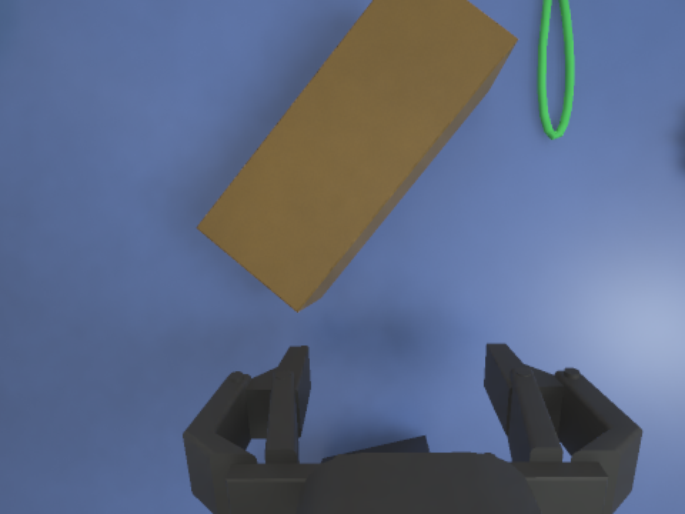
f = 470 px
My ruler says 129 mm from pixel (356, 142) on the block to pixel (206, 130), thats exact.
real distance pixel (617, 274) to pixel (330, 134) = 191 mm.
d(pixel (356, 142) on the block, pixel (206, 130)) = 129 mm.
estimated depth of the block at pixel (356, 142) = 222 mm.
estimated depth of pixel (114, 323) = 314 mm.
